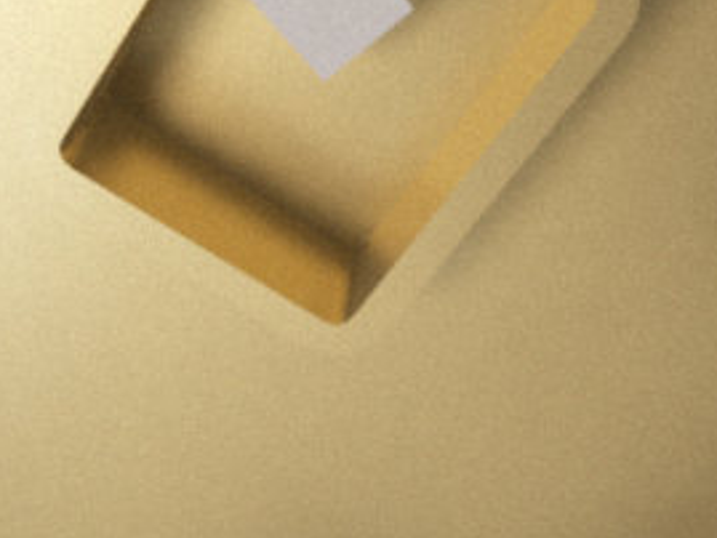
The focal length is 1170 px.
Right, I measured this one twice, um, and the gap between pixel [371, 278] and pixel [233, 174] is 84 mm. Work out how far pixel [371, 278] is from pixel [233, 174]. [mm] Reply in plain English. Using the given value, 84 mm.
